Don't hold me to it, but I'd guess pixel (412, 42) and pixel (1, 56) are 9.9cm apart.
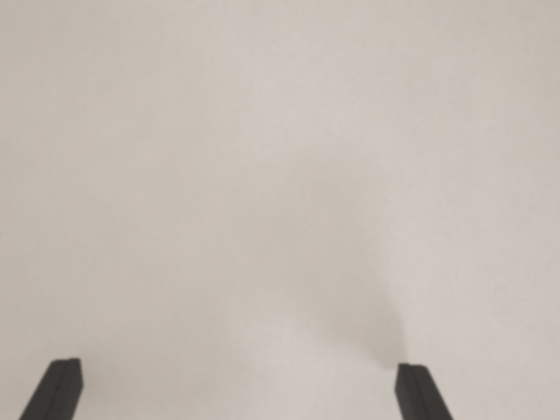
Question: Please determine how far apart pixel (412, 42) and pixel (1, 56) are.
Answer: My estimate is 8.9cm.

